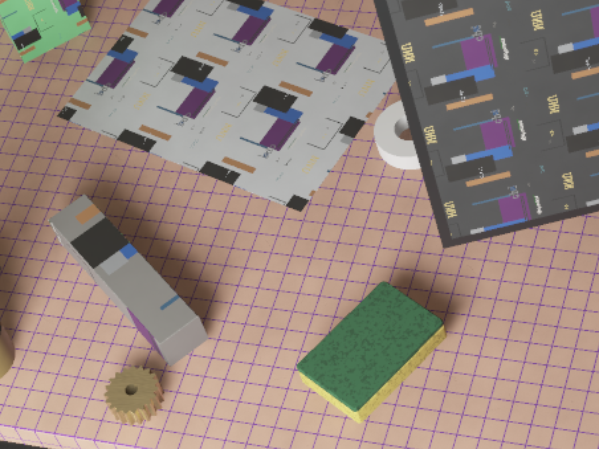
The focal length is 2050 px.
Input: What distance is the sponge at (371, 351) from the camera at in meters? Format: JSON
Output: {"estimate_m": 1.75}
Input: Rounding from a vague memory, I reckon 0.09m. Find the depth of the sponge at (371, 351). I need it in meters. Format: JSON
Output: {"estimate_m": 1.75}
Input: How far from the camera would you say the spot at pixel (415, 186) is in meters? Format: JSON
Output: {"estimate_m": 1.88}
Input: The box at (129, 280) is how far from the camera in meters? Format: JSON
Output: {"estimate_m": 1.84}
